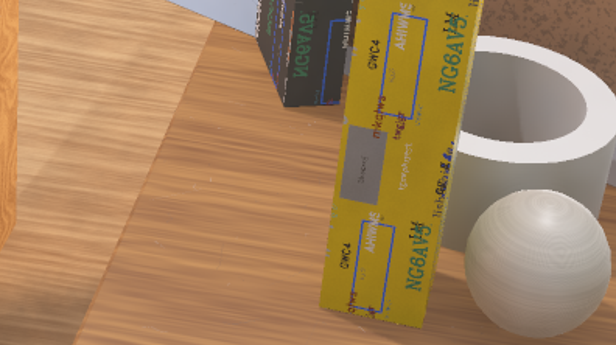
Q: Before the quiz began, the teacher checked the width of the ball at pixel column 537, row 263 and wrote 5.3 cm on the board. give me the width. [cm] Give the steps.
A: Actual size ≈ 5.3 cm (your figure)
So the width is 5.3 cm.
